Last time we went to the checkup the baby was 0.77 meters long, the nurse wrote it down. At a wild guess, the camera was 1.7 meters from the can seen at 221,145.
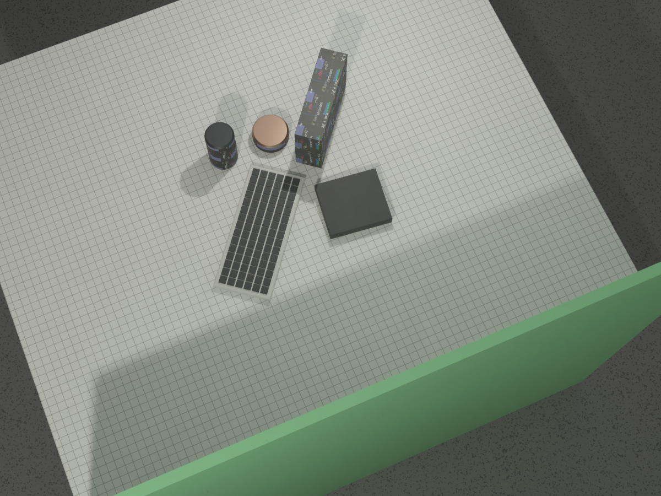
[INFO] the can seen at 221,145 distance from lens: 2.3 meters.
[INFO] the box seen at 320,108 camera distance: 2.3 meters.
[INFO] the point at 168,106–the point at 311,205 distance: 0.4 meters.
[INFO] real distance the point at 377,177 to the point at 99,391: 0.8 meters.
